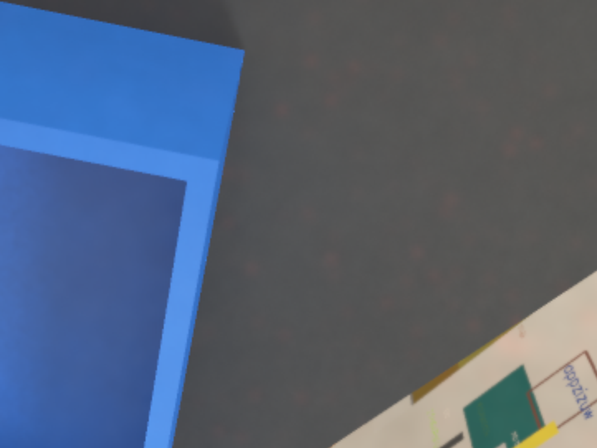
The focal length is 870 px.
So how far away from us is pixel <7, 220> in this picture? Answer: 0.239 m.
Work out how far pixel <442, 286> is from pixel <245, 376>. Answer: 0.066 m.
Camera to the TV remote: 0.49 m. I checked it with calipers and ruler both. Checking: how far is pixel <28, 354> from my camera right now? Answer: 0.259 m.
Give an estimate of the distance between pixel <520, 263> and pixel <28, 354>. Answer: 0.147 m.
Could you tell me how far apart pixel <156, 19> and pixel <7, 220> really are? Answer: 0.071 m.
